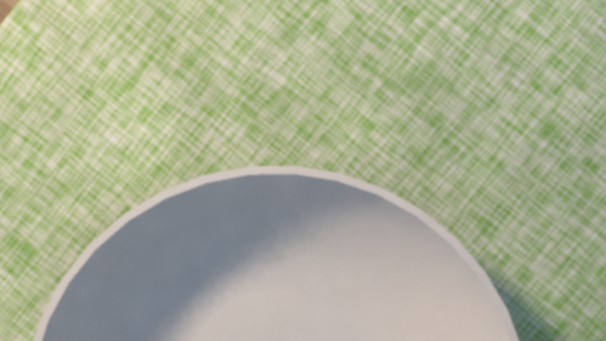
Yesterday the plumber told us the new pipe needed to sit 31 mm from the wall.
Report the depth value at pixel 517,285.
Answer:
roughly 272 mm
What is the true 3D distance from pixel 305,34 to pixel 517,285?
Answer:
roughly 146 mm
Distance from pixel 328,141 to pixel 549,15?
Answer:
roughly 111 mm
